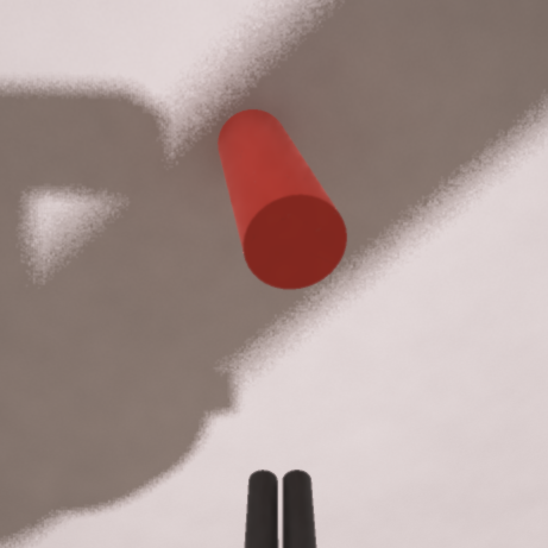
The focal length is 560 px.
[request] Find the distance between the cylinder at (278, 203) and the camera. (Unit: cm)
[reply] Roughly 10 centimetres.
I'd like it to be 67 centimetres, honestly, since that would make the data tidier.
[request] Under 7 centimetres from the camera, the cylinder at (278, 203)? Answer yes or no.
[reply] no
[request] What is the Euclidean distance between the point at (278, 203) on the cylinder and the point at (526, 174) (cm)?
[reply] Looks like 11 centimetres.
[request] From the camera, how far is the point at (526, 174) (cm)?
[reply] About 17 centimetres.
